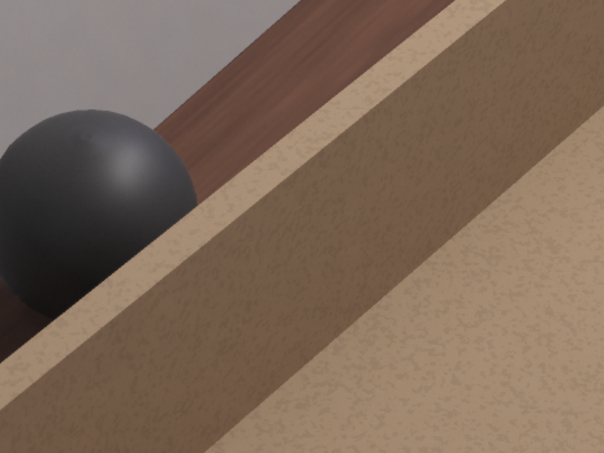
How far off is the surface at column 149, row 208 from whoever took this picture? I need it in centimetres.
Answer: Estimated at 79.2 centimetres.
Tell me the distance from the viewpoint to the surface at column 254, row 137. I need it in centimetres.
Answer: Its depth is about 88.2 centimetres.
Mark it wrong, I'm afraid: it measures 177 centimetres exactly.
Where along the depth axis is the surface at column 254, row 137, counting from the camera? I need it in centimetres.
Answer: No need to estimate: it's 177 centimetres.
